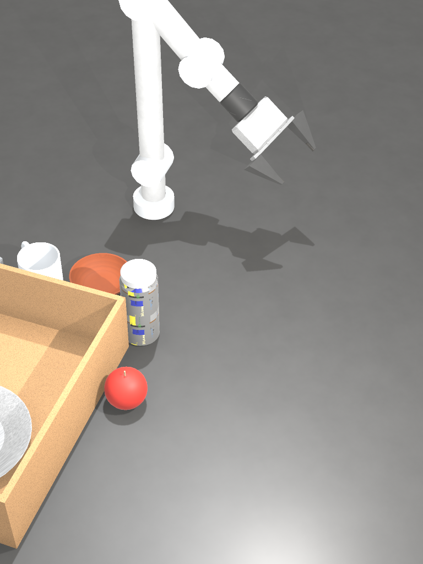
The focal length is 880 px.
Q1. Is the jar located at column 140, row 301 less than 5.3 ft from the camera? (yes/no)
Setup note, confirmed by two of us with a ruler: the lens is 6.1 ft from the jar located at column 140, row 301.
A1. no

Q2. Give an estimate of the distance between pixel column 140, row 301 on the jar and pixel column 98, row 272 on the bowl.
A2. 1 ft

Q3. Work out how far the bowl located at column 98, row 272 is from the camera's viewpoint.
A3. 7 ft

